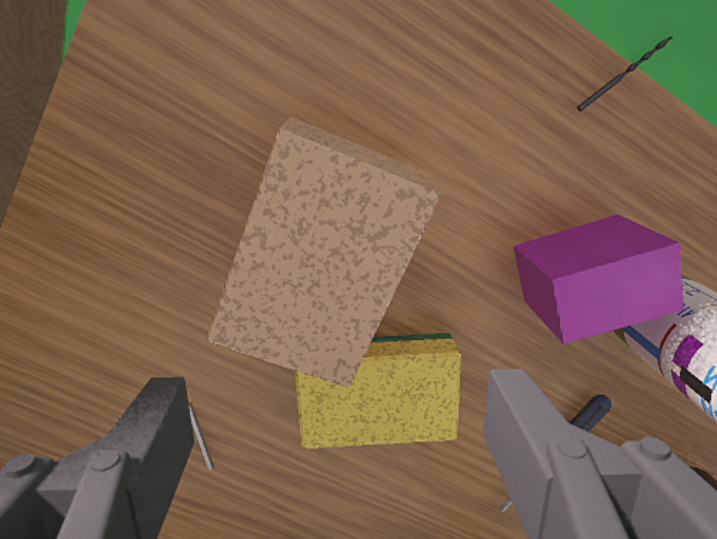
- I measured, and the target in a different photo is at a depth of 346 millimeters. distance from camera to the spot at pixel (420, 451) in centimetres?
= 33.5
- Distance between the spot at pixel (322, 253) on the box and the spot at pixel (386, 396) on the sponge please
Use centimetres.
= 11.7
